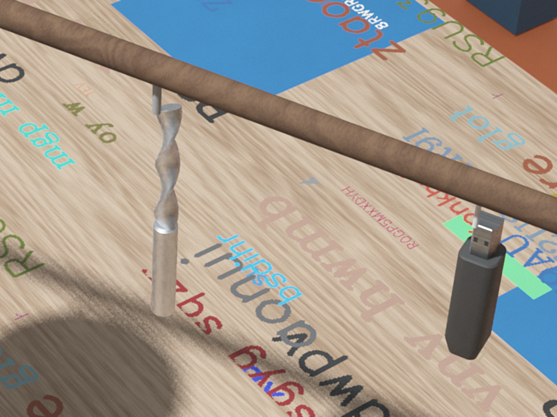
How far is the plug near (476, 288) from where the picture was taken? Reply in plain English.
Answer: In camera coordinates, the plug near (476, 288) has a depth of 0.588 m.
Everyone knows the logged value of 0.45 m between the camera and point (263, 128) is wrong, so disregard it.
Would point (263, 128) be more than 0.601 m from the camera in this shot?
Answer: yes
